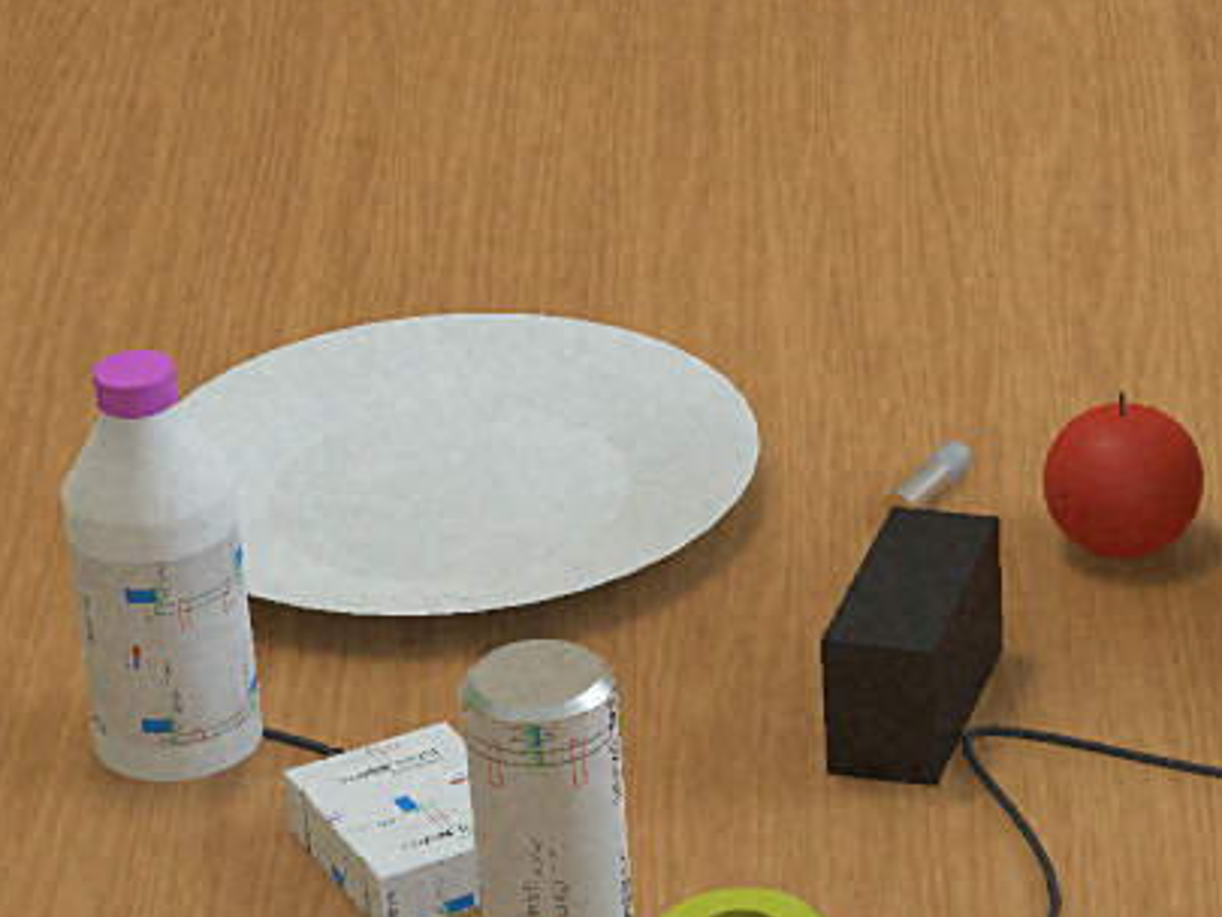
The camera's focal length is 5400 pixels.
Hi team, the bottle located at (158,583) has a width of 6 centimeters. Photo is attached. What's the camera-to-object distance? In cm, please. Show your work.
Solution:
Physical span = 6.0 cm (your figure)
Endpoints: (75, 575), (239, 555)
Span in pixels = √((239 - 75)² + (575 - 555)²) = 165 px
Depth = focal length × physical span / span in pixels = 5400 × 6.0 / 165 = 196.4 cm
